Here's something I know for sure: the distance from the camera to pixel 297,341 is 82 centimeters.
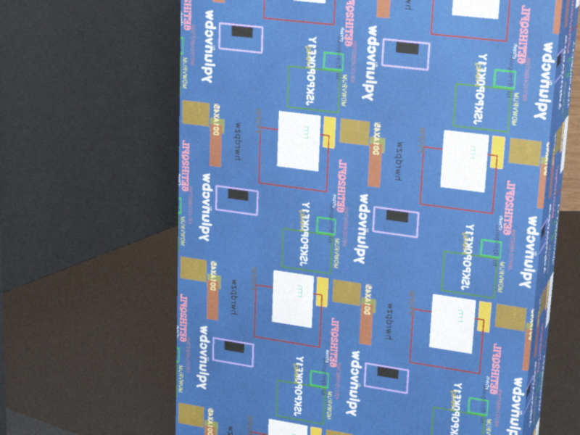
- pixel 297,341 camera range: 82 centimeters.
